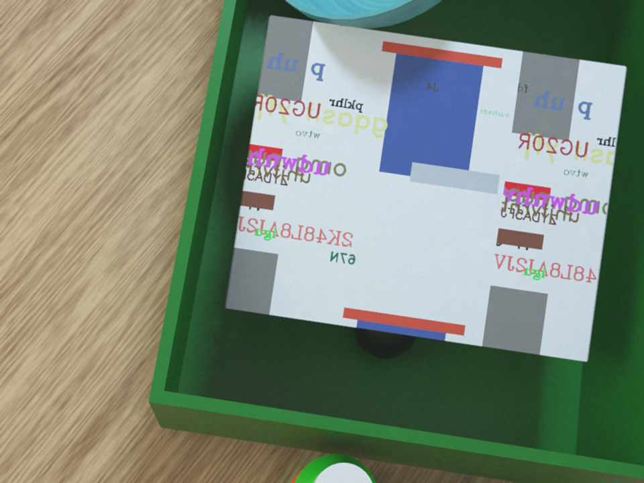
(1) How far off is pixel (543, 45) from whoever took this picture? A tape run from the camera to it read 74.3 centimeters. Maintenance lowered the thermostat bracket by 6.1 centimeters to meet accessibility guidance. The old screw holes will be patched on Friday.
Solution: That's given as 74.3 centimeters.
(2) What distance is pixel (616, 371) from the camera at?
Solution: The depth is 61.9 centimeters.
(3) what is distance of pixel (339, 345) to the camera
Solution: Depth: 67.4 centimeters.
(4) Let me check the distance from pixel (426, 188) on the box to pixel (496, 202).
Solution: I get 3.8 centimeters.
